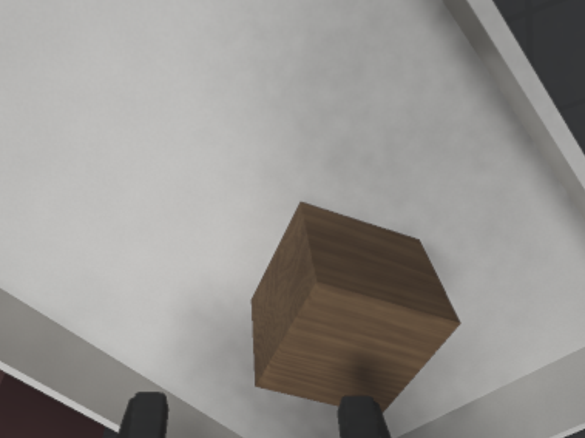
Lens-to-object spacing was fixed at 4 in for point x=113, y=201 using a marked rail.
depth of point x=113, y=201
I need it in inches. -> 4 in
